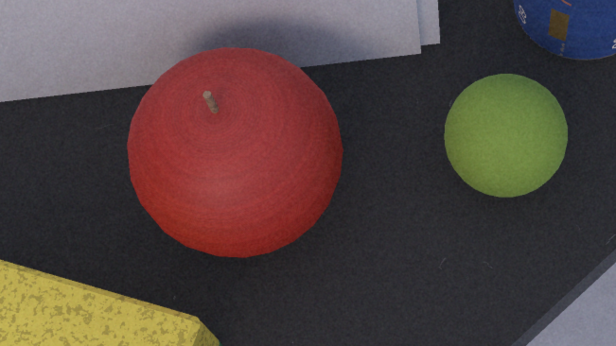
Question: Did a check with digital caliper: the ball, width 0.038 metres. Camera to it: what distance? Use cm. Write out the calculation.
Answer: Physical size = 3.8 cm (as stated)
Opposite edges: (445, 135), (567, 135)
Apparent size = 567 − 445 = 122 px
Focal length ≈ 1050 px
Distance from the camera = focal length × physical size / apparent size = 1050 × 3.8 / 122 = 32.7 cm
